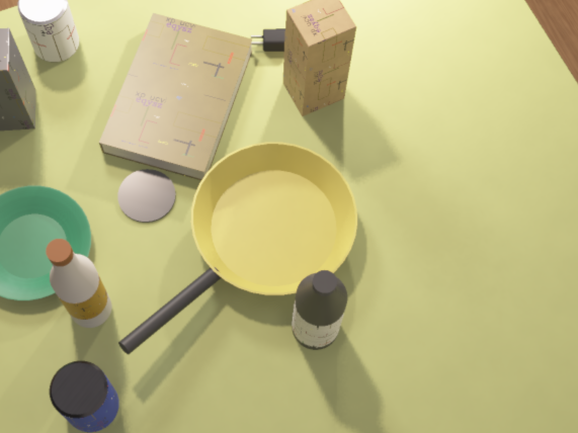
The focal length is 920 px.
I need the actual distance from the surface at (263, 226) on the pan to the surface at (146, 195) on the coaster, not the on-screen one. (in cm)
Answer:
18.2 centimeters
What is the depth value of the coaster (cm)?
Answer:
138 centimeters
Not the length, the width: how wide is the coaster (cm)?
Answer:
8.3 centimeters
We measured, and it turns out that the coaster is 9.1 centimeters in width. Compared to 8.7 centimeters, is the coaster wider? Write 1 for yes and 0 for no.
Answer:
1
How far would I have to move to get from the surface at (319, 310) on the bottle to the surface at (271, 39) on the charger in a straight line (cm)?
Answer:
55.5 centimeters
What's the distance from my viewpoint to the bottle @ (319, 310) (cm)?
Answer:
126.8 centimeters
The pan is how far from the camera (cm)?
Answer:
149.6 centimeters
